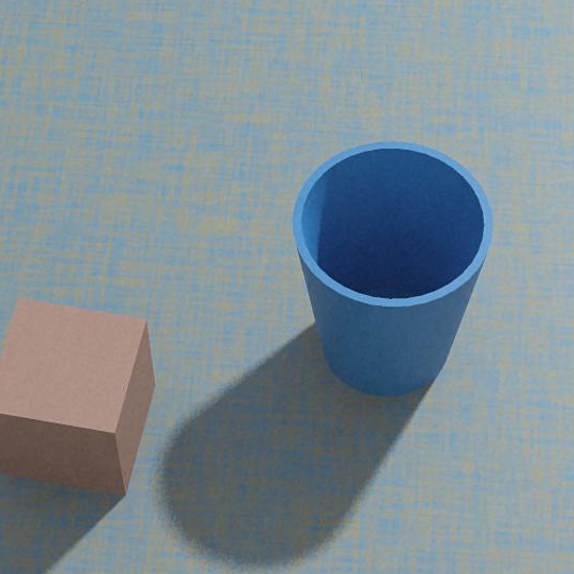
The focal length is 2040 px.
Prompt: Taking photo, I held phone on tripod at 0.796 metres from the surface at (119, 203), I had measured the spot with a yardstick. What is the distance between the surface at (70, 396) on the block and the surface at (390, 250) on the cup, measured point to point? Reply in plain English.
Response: It comes to 0.135 metres.

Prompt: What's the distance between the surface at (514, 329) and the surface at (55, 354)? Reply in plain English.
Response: I get 0.175 metres.

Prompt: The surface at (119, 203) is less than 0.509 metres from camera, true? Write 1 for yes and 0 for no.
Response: 0

